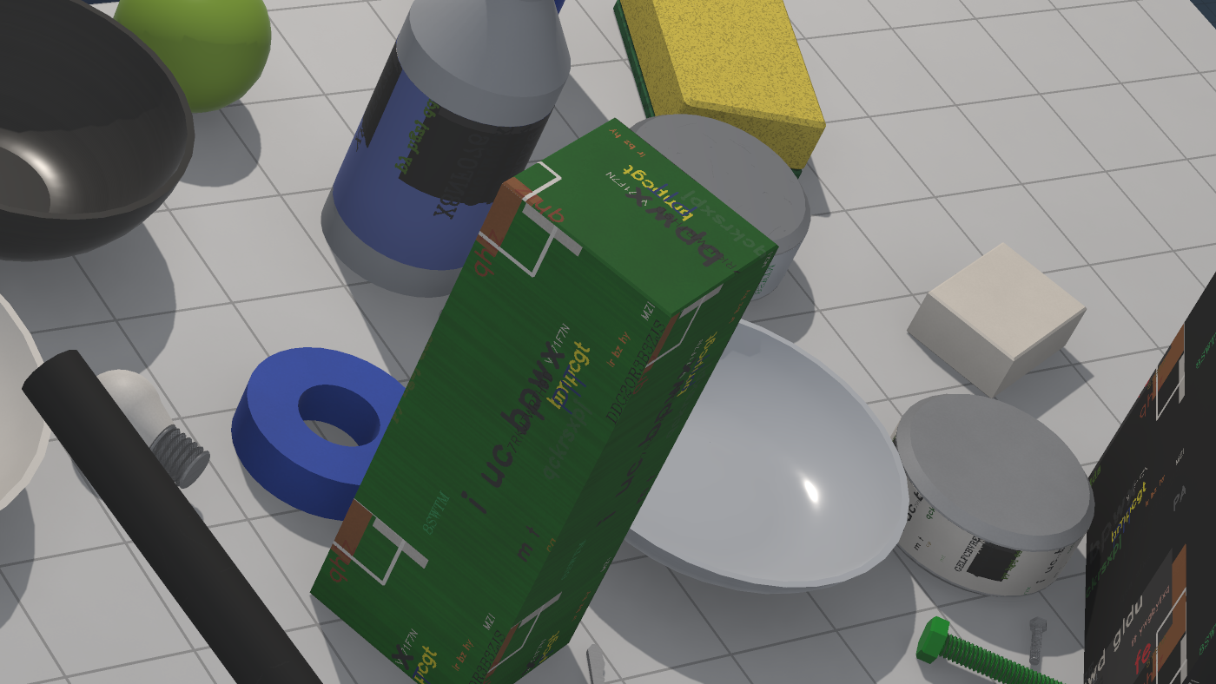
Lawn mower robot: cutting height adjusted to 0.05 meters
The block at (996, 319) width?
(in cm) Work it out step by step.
Depth ≈ 178.8 cm
Edge pixels: (947, 279), (1046, 359)
Apparent span = √((1046 − 947)² + (359 − 279)²) = 127 px
Focal length ≈ 4310 px
Physical span = depth × apparent span / focal length = 178.8 × 127 / 4310 = 5.3 cm
